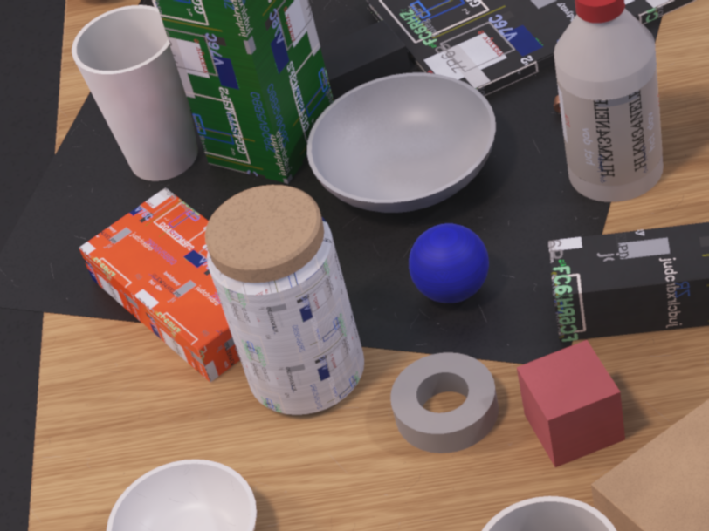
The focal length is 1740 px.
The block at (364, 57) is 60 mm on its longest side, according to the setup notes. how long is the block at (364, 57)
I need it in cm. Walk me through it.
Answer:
Real span ≈ 6.0 cm (as stated)
So the length is 6.0 cm.
